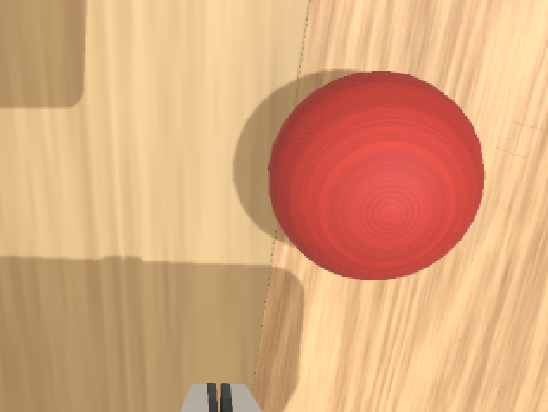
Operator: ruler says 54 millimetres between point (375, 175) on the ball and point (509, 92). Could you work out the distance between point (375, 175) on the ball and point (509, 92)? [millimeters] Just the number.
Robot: 54
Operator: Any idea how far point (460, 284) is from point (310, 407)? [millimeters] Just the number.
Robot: 51
